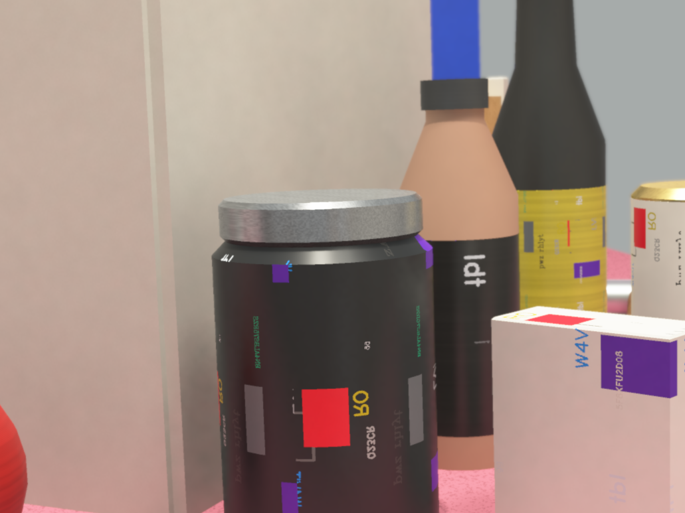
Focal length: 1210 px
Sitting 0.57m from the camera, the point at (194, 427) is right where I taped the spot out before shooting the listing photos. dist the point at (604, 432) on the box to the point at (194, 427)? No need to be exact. 0.19m
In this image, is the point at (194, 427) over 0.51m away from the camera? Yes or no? yes
